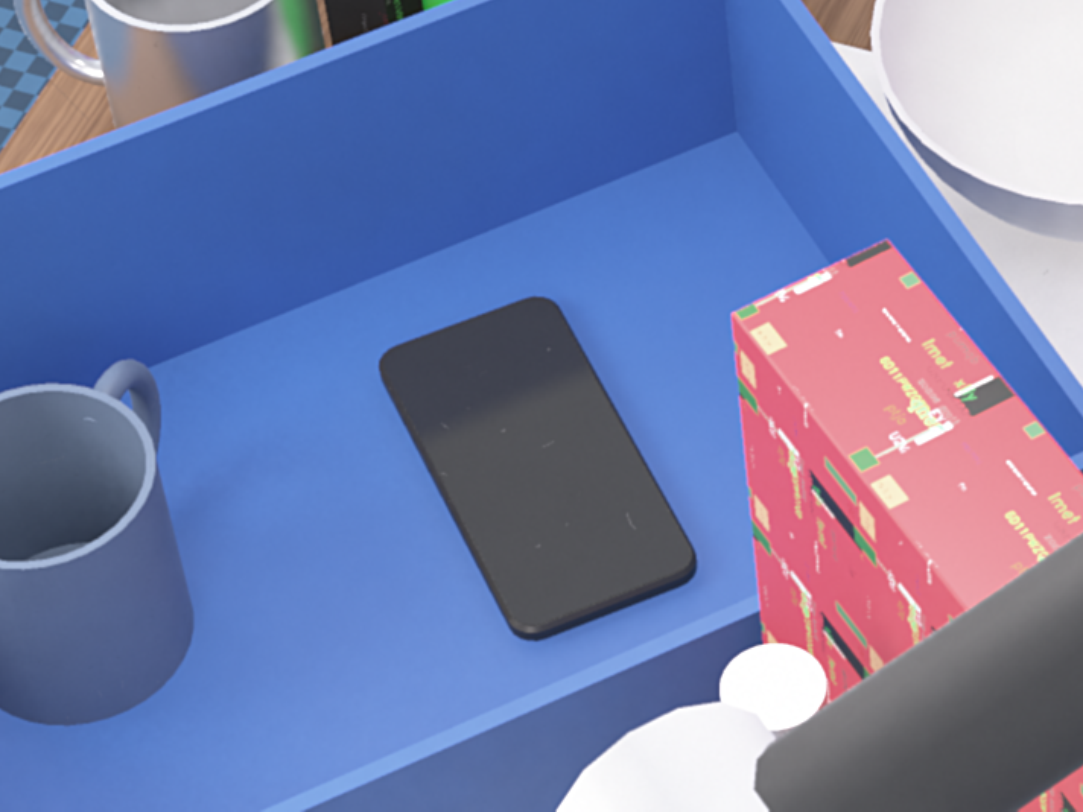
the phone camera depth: 1.68 m
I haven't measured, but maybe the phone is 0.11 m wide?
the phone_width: 0.07 m
